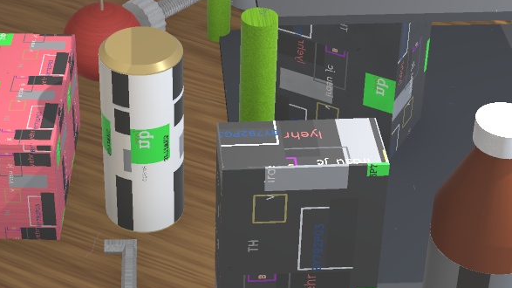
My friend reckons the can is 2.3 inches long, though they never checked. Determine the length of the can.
approximately 5.5 inches
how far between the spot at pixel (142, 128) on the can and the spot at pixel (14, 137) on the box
approximately 3.2 inches
